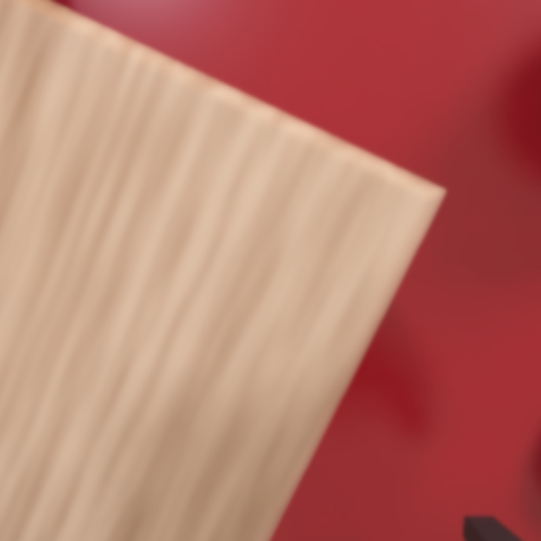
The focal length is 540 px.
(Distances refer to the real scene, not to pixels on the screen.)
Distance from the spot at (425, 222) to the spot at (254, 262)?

1.5 cm

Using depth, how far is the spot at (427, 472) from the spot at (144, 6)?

11.7 cm

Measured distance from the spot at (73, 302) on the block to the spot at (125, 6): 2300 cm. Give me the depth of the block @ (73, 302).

4.5 cm

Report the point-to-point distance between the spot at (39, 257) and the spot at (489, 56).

10 cm

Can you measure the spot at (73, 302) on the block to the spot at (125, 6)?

It looks closer to 8.6 cm, so I'd double-check that 2300 cm.

